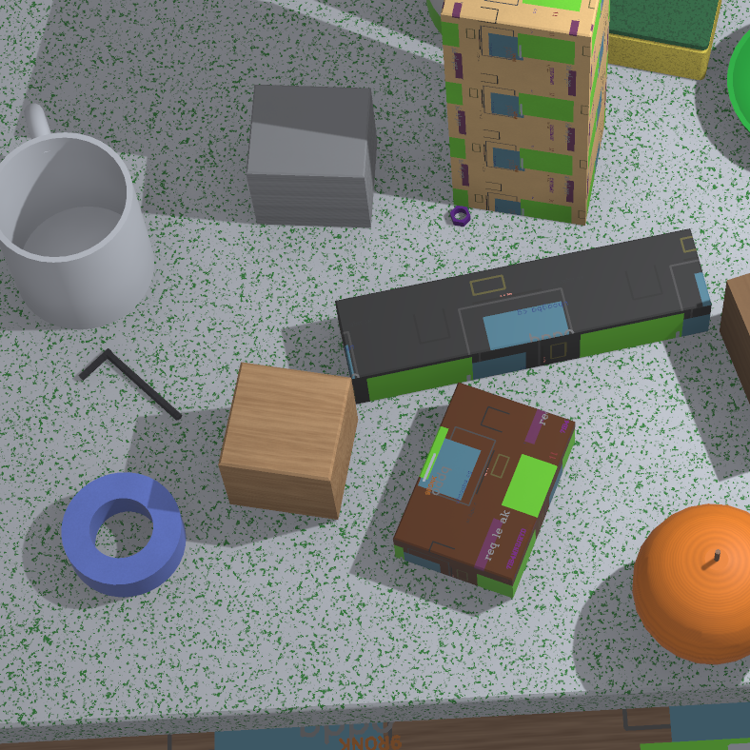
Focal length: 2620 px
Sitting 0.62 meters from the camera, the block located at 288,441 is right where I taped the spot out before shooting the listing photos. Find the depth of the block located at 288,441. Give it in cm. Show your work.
Depth ≈ 62.0 cm, as given
So the depth is 62.0 cm.
